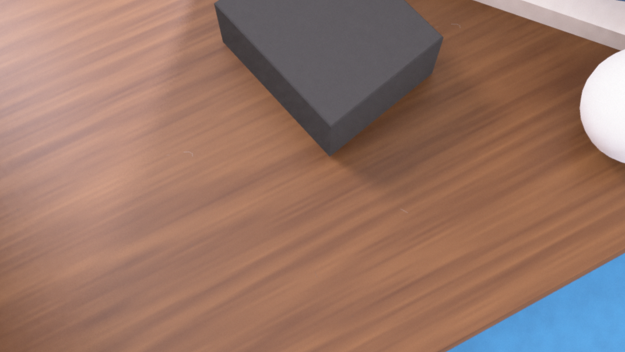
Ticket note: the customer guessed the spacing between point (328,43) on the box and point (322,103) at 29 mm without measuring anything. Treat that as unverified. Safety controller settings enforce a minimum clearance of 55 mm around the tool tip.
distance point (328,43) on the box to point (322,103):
37 mm.
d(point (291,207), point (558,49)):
196 mm.
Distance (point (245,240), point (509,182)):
158 mm.
